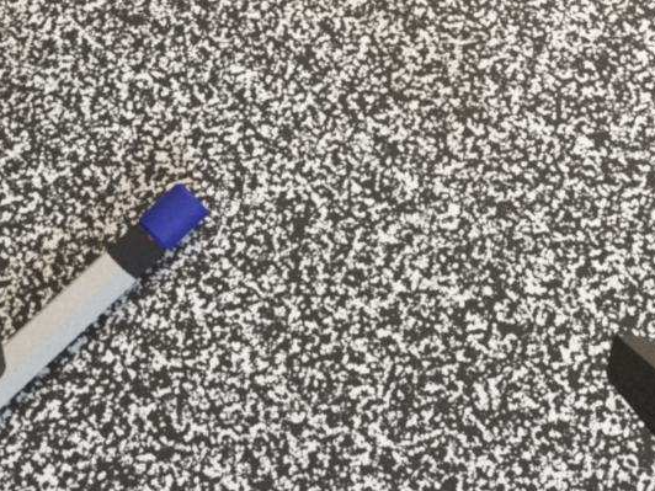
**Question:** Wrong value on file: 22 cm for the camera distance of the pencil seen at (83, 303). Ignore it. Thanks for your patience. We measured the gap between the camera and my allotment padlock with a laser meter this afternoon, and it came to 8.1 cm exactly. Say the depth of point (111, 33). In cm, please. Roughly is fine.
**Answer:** 15

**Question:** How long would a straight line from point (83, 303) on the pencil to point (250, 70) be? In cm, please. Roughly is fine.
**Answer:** 7

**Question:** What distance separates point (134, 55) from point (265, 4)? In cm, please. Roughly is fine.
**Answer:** 4

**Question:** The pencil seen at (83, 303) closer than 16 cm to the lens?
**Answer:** yes

